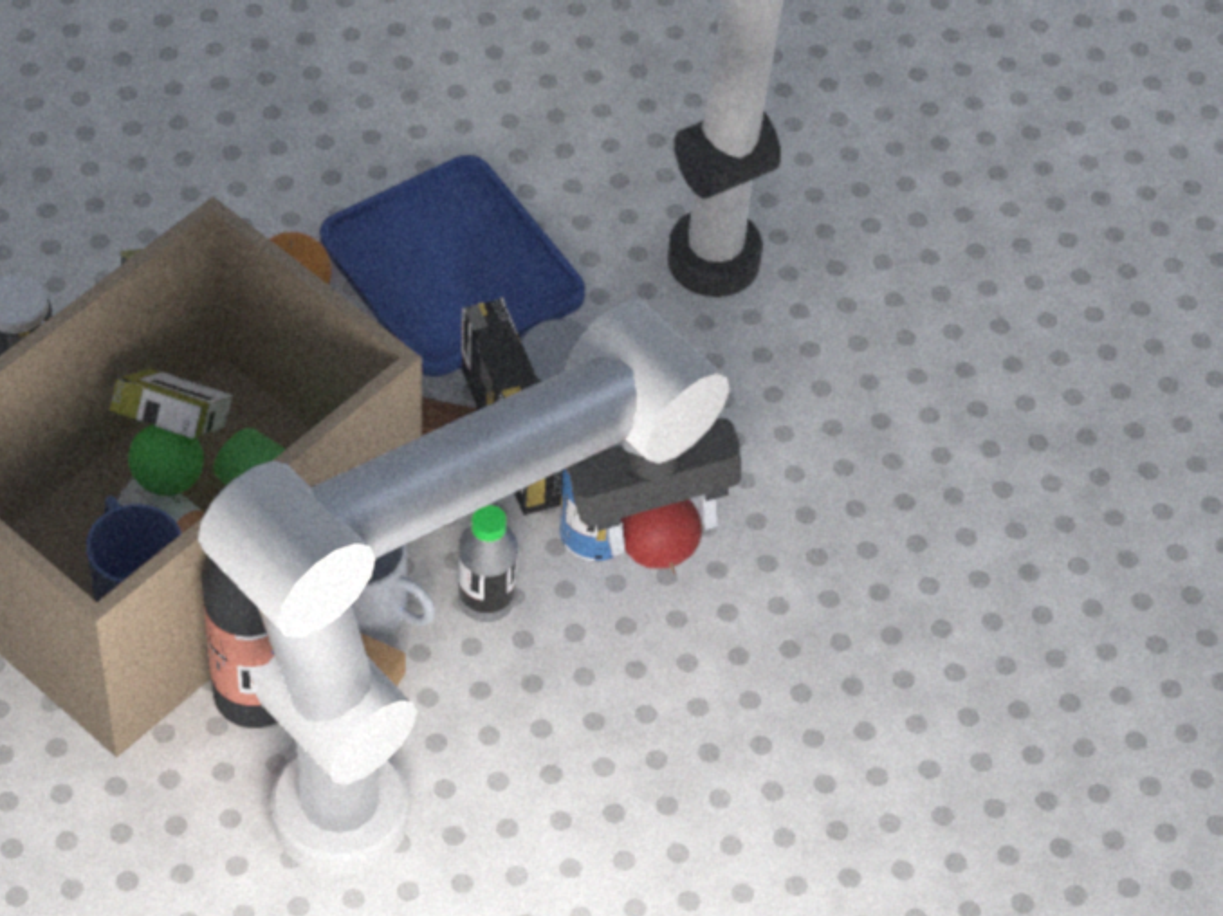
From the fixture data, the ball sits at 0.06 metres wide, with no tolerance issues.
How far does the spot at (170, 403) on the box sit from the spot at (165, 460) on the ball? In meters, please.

0.05 metres

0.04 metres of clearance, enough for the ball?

no

